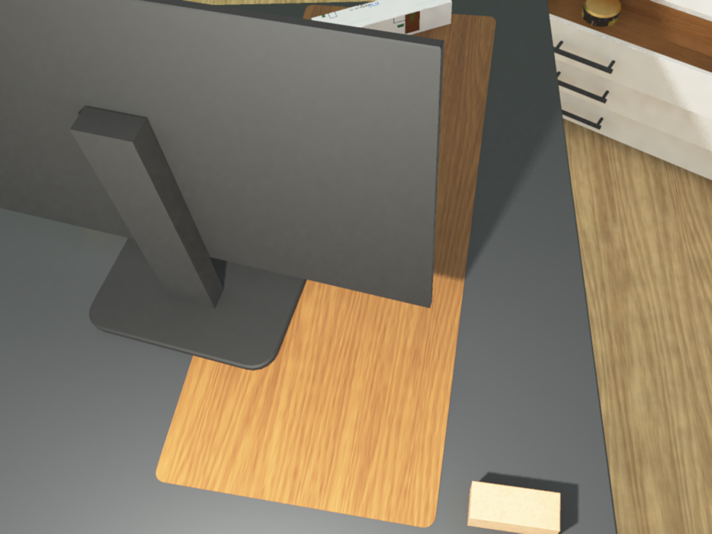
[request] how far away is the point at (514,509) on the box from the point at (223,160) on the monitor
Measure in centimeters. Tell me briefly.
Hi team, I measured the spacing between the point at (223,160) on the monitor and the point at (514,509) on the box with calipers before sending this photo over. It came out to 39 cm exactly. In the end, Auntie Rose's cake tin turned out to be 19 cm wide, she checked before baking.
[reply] From what you told me, 39 centimeters.
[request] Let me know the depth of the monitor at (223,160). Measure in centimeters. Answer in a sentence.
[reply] It's 58.6 centimeters away.
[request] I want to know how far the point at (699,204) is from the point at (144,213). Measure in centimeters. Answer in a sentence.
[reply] It comes to 147.8 centimeters.
